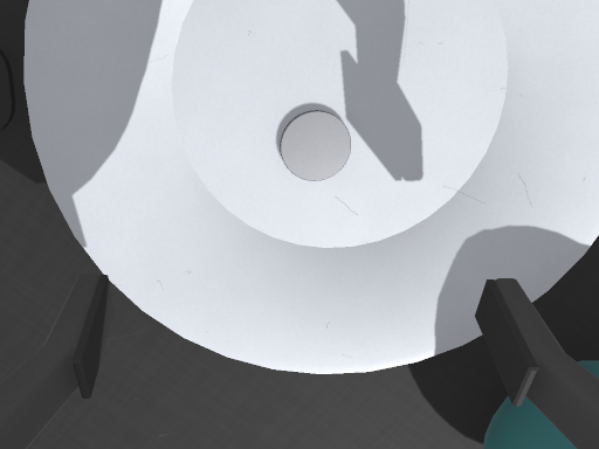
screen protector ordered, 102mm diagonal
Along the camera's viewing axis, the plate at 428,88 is 153mm out.
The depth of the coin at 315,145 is 152mm.
